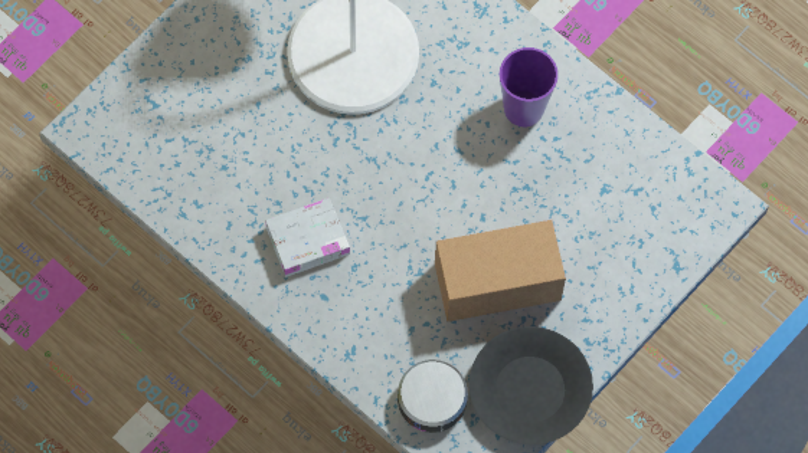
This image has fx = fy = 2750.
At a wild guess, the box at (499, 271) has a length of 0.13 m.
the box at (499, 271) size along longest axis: 0.15 m
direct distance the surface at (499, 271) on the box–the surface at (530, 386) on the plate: 0.15 m
